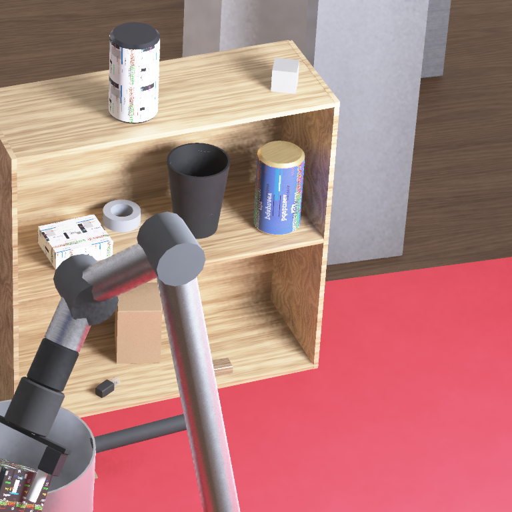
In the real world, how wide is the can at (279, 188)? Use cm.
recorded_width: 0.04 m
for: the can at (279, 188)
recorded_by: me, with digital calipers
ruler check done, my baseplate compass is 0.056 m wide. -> 4 cm
